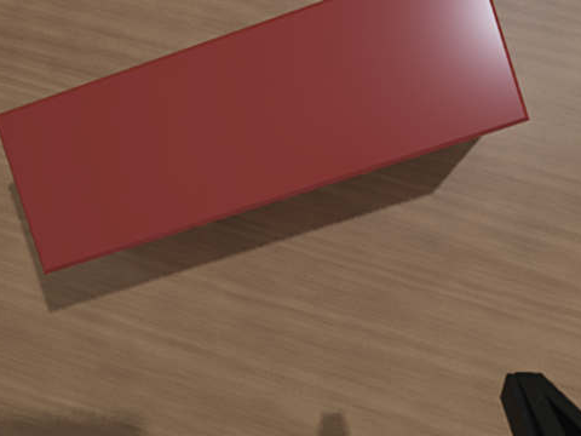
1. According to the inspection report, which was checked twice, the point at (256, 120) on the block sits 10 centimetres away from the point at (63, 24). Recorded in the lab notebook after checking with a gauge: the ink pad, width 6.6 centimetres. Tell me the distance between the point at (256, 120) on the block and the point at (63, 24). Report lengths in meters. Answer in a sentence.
Taking depth into account, the point at (256, 120) on the block and the point at (63, 24) are 0.1 meters apart.
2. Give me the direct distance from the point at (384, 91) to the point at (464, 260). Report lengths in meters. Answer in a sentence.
The direct distance between the point at (384, 91) and the point at (464, 260) works out to 0.081 meters.
